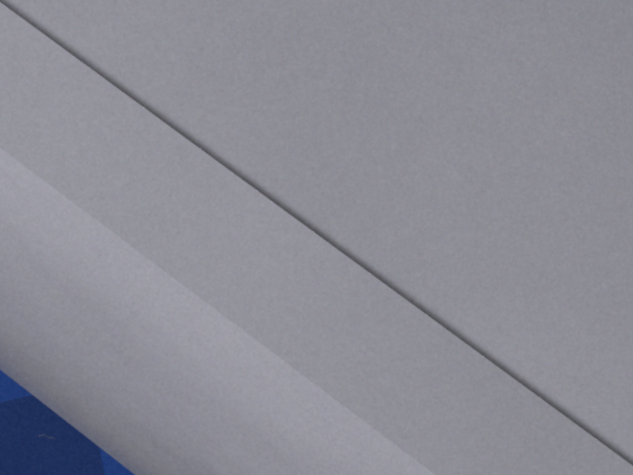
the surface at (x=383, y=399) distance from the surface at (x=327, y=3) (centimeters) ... 5
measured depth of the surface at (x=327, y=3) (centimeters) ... 21
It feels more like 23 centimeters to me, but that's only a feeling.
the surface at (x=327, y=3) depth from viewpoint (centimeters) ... 21
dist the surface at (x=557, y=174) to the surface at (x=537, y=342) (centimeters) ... 2
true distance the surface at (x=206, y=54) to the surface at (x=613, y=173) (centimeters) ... 5
